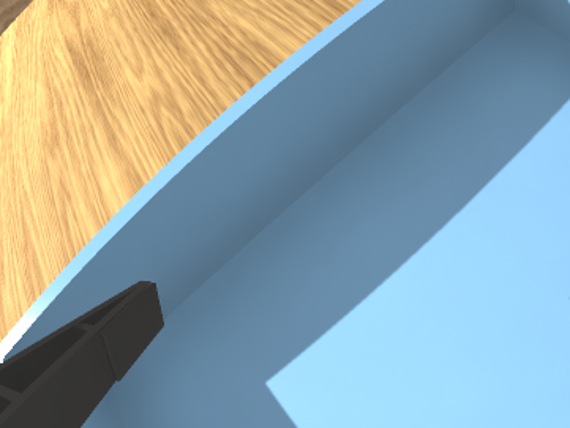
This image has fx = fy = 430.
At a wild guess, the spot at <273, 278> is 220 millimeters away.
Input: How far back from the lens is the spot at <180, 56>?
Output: approx. 264 millimeters
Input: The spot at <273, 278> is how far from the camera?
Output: approx. 174 millimeters
